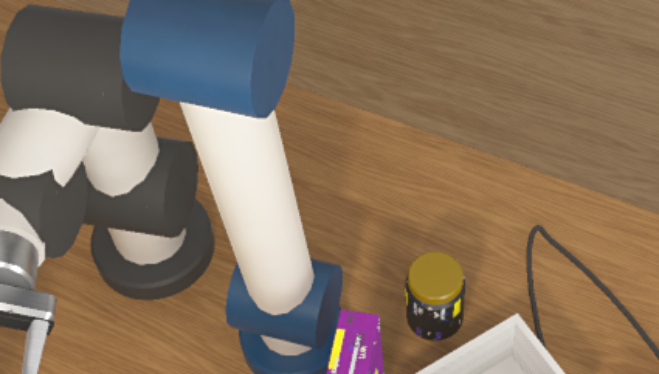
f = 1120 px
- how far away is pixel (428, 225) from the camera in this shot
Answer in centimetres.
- It's 135.3 cm away.
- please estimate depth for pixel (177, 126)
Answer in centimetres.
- It's about 146.9 cm away.
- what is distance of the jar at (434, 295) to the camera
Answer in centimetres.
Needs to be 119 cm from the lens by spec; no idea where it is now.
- 118.6 cm or so.
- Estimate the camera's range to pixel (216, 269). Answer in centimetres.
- Its depth is about 134 cm.
